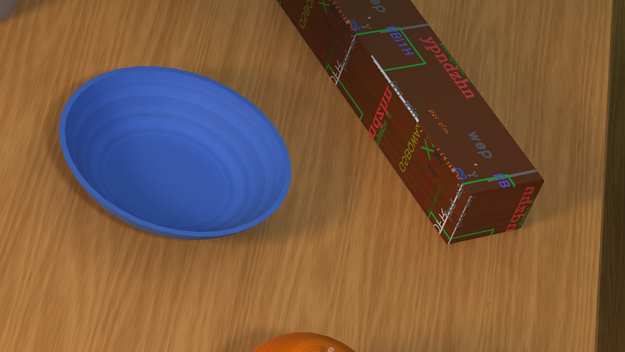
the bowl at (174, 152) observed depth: 1.176 m
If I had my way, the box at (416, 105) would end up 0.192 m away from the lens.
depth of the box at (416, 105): 1.203 m
